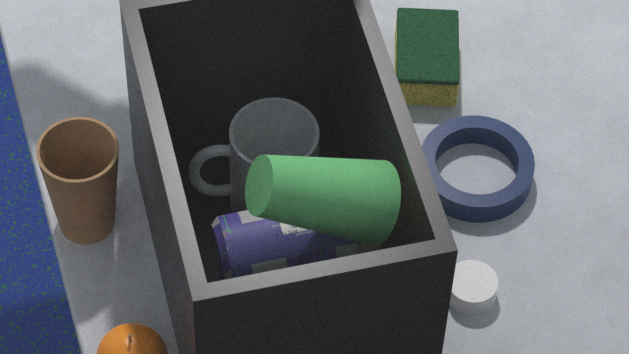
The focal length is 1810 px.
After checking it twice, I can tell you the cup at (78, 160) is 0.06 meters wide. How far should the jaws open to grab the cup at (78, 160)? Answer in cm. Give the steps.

Real span = 6.0 cm, as given
There's nothing to calculate: the width is 6.0 cm.
